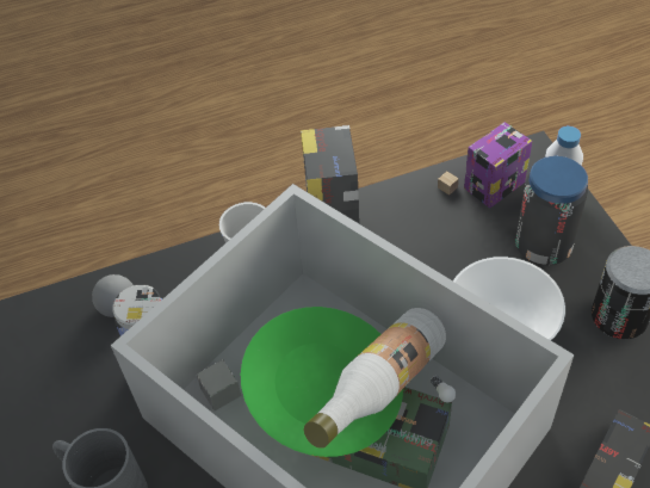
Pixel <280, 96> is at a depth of 2497 mm.
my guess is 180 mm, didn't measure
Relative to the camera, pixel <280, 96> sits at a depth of 2497 mm.
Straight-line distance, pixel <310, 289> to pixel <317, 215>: 154 mm.
